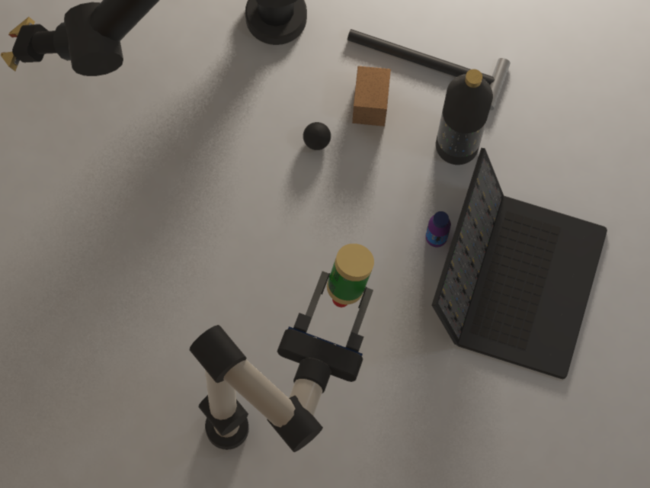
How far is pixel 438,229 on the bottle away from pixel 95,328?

Approximately 0.69 m.

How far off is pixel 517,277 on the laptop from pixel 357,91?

The distance is about 0.48 m.

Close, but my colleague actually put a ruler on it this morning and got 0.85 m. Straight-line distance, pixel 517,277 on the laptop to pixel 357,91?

From what you told me, 0.85 m.

